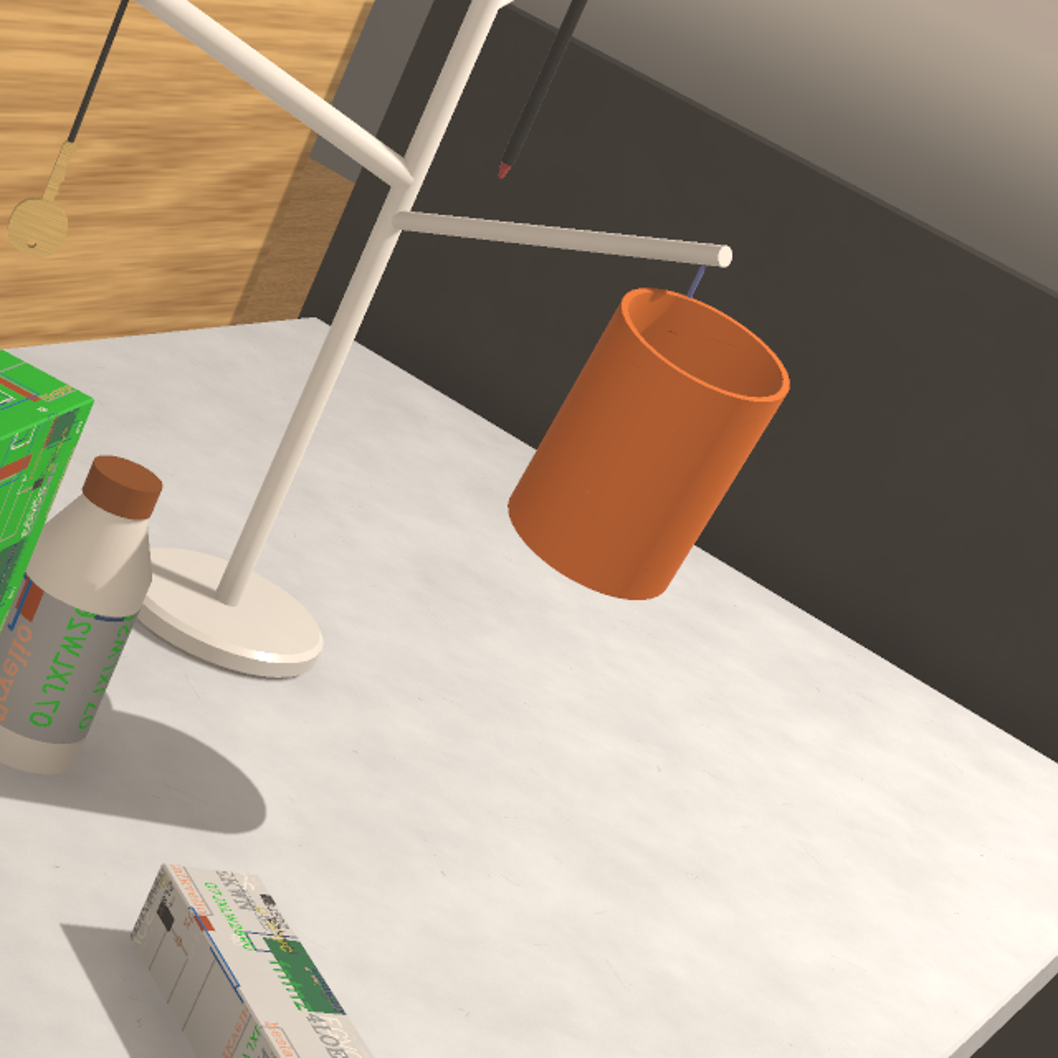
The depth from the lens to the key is 125.3 cm.
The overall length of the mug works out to 12.7 cm.
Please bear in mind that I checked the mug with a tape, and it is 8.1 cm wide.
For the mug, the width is 8.1 cm.
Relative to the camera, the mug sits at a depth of 120.1 cm.
